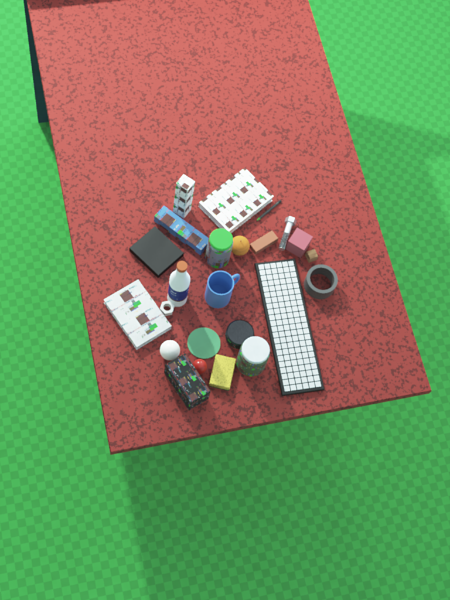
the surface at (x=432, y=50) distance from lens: 15 feet
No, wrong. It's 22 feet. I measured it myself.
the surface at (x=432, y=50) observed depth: 22 feet
